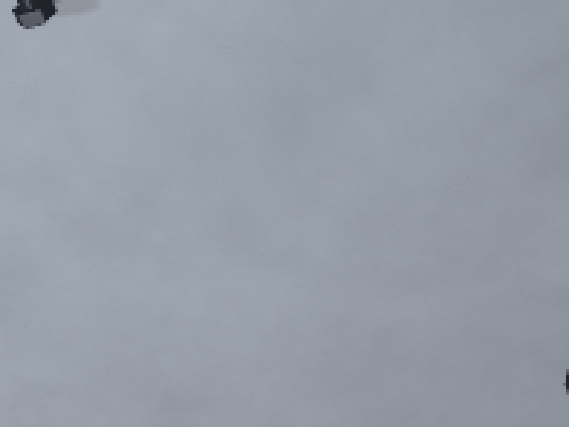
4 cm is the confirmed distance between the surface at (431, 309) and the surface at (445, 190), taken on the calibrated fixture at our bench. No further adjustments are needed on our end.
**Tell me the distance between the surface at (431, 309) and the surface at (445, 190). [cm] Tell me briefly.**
4 cm

